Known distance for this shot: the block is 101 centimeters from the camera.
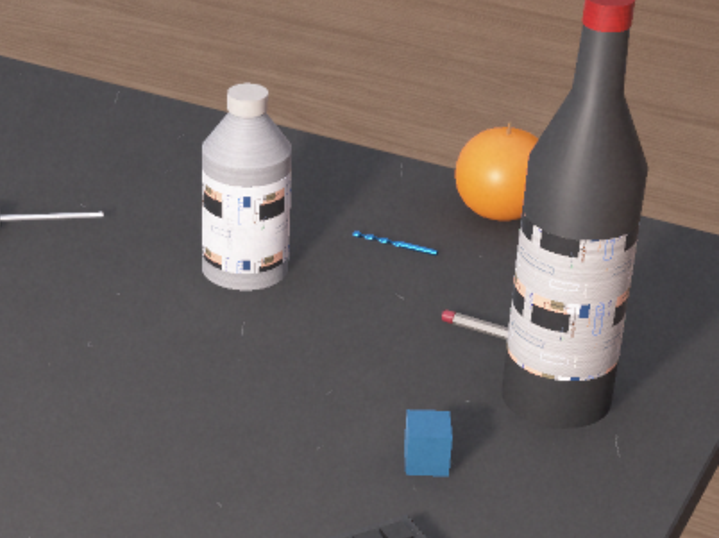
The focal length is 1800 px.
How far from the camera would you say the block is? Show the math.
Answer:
Distance = 101.0 cm (your figure)
No estimate is needed, so the answer is 101.0 cm.
